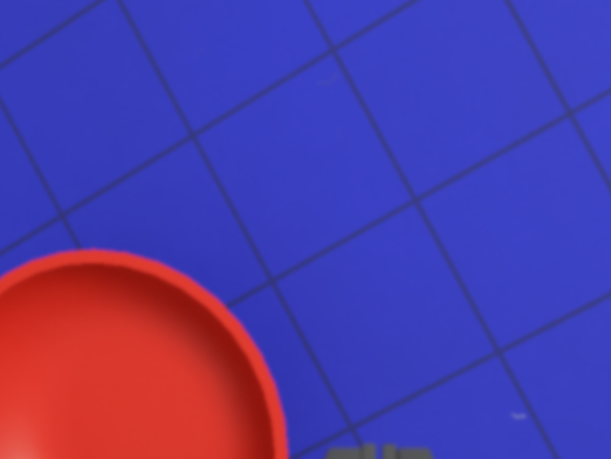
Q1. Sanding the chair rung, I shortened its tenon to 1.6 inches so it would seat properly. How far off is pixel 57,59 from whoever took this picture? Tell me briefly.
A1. Roughly 9.7 inches from the viewpoint.

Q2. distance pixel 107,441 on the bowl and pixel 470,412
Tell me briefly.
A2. approx 3.8 inches

